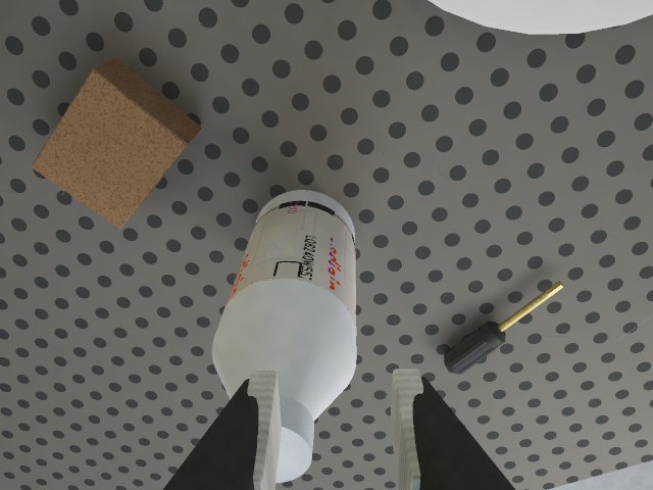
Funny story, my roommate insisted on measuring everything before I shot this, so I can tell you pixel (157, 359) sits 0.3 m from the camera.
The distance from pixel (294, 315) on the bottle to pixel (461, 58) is 0.129 m.
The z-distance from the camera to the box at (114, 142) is 0.209 m.
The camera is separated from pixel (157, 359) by 0.3 m.
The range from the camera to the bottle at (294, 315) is 0.162 m.
